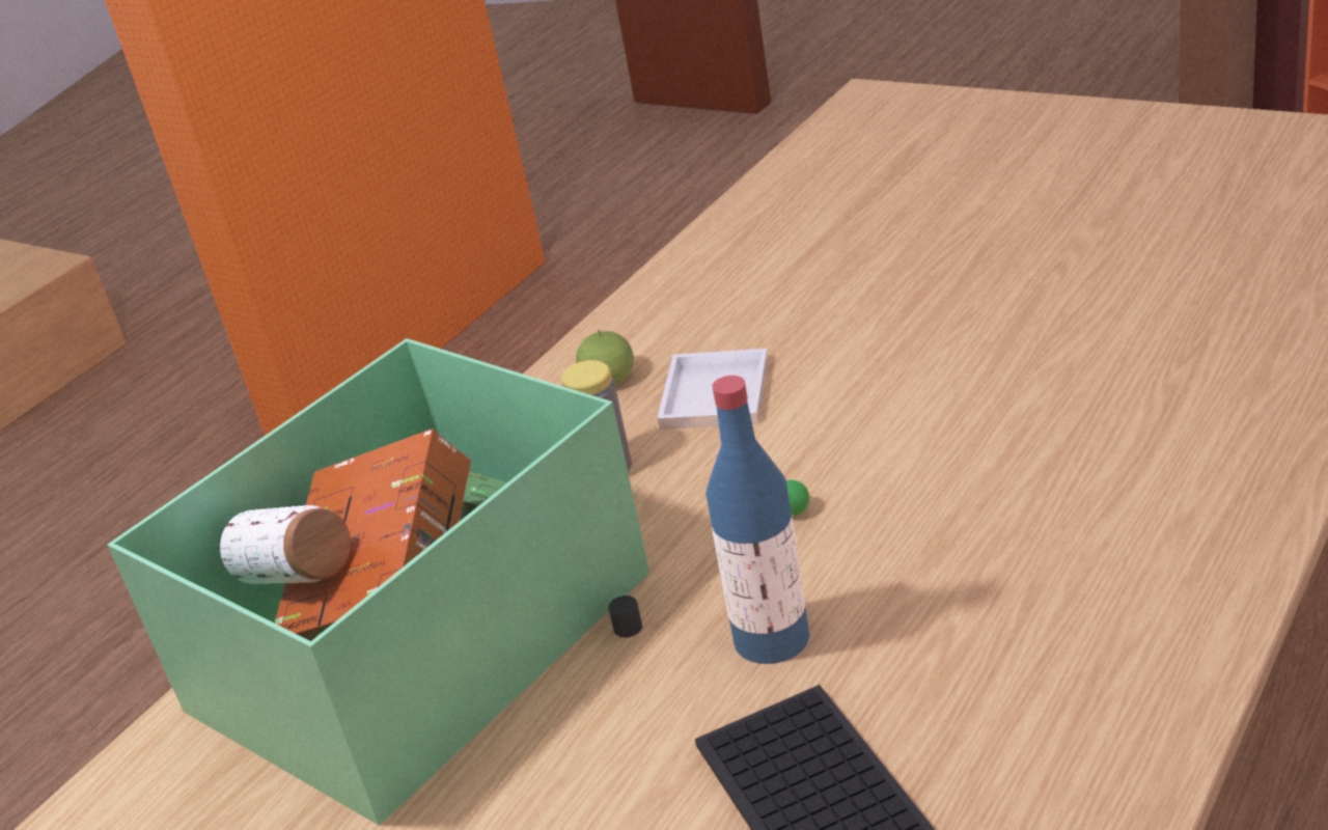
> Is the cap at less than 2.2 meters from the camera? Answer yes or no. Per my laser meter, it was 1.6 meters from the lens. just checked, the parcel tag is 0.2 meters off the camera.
yes
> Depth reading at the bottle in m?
about 1.5 meters
